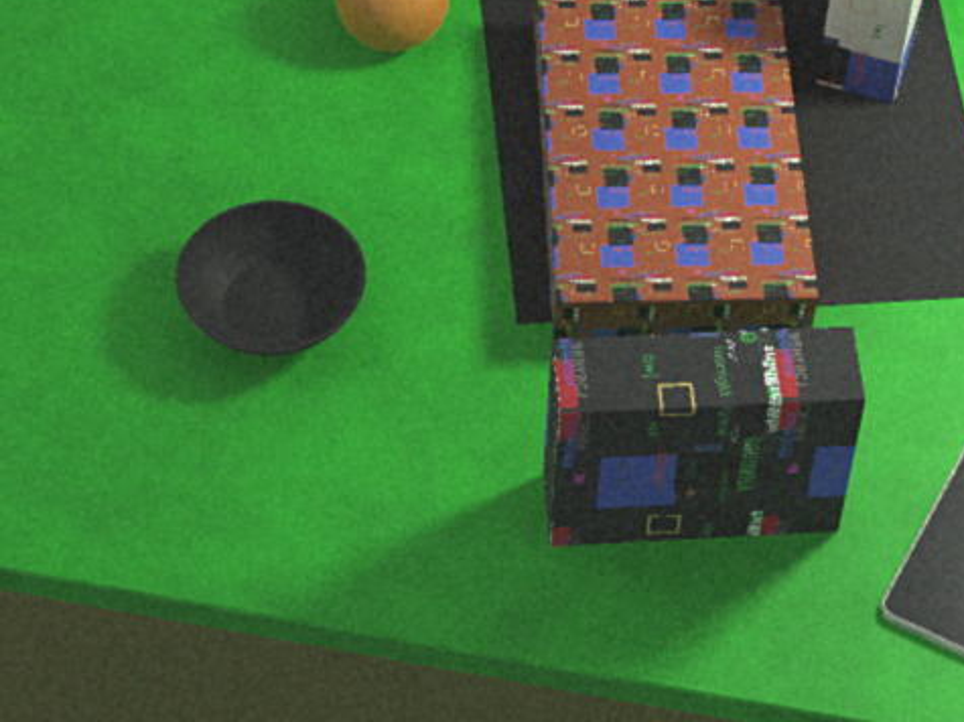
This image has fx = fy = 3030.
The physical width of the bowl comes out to 0.12 m.
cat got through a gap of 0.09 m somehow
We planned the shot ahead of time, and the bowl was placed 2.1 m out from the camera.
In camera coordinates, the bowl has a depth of 2.1 m.
